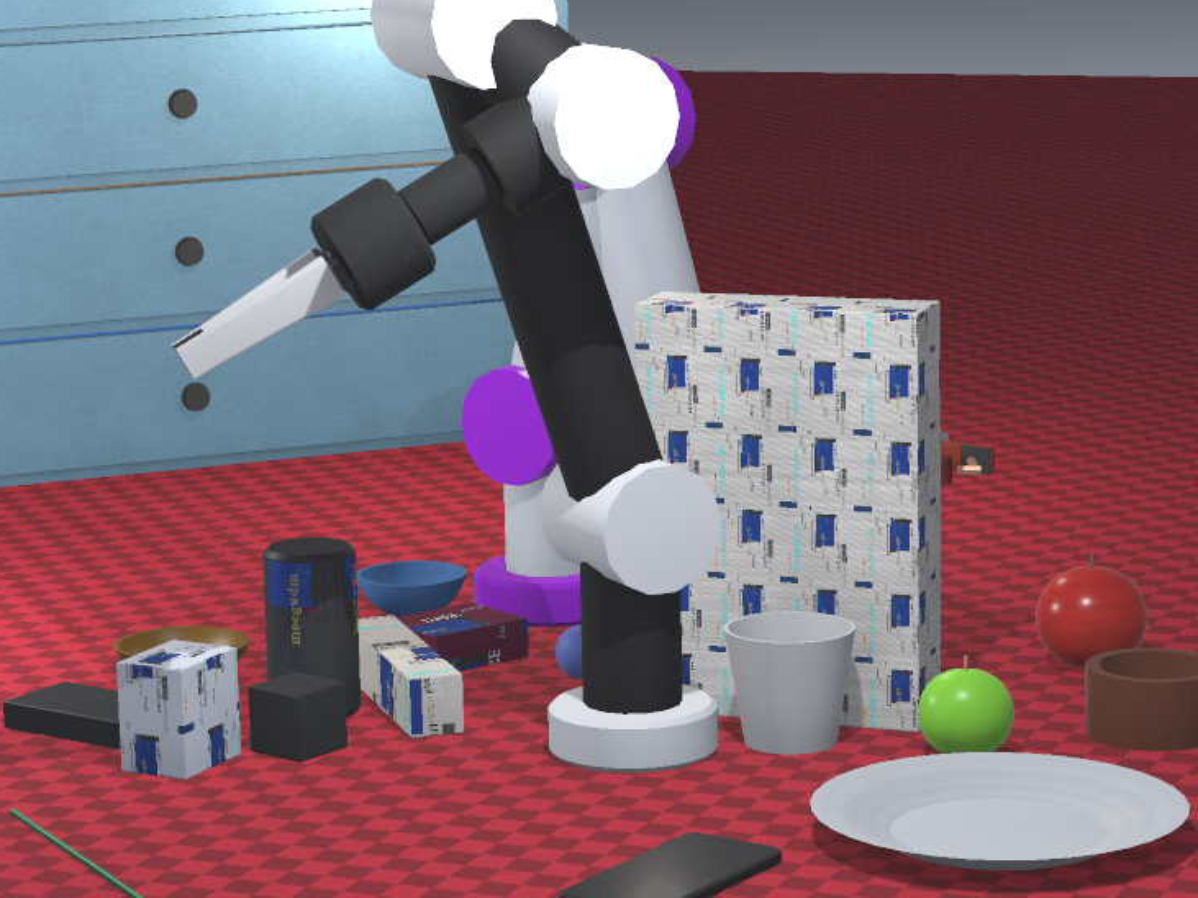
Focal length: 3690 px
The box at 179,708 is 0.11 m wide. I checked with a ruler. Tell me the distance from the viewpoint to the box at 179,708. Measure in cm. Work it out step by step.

True size ≈ 11.0 cm, as given
Edges: (120, 712), (238, 707)
Size in pixels = √((238 - 120)² + (712 - 707)²) = 118 px
Depth = focal length × true size / size in pixels = 3690 × 11.0 / 118 = 344.0 cm
